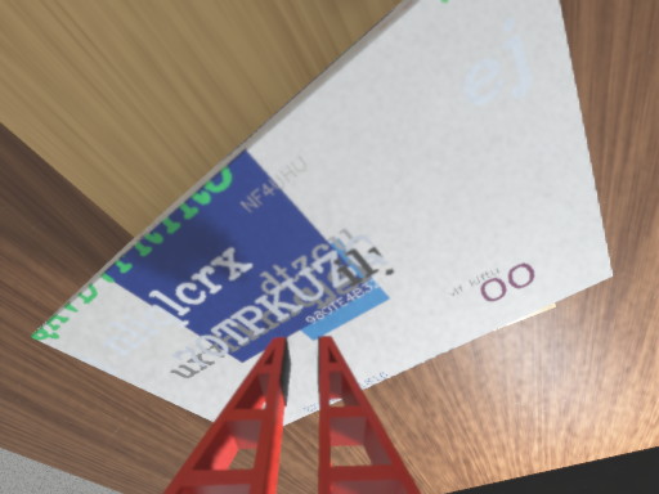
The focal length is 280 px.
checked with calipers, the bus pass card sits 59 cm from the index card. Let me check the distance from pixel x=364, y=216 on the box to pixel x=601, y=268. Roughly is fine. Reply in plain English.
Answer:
~10 cm
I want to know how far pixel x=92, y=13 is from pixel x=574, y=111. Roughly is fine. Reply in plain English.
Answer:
About 19 cm apart.
